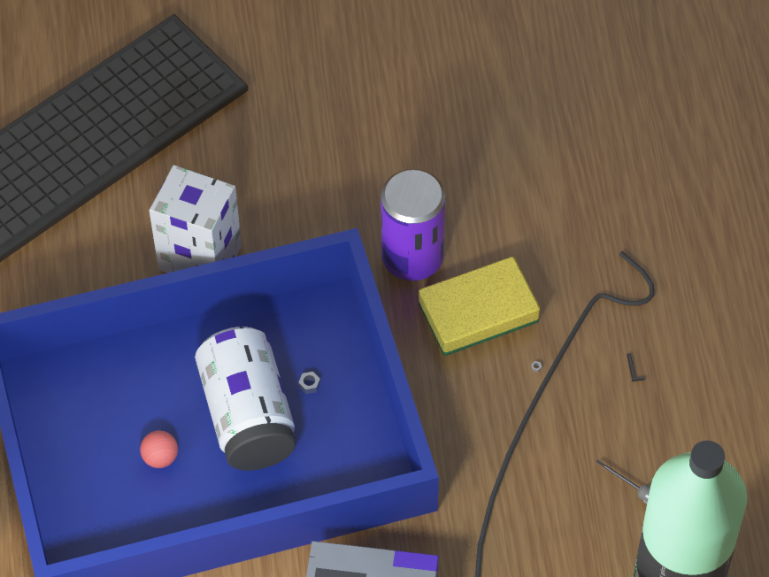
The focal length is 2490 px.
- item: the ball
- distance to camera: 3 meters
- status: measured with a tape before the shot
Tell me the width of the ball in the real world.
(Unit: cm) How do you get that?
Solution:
Depth ≈ 300.0 cm (from the question)
Opposite edges: (140, 449), (177, 449)
Size in pixels = 177 - 140 = 37 px
Real size = depth · size in pixels / focal length = 300.0 · 37 / 2490 = 4.5 cm
